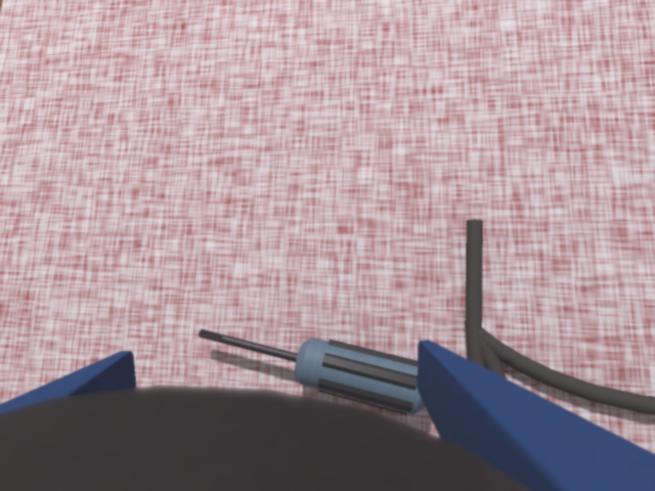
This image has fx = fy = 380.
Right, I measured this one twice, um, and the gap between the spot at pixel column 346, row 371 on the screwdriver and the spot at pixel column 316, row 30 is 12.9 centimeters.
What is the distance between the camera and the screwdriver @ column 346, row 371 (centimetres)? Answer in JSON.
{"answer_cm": 11.3}
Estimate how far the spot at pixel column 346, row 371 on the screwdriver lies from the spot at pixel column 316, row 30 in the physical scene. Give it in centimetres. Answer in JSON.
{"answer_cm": 12.9}
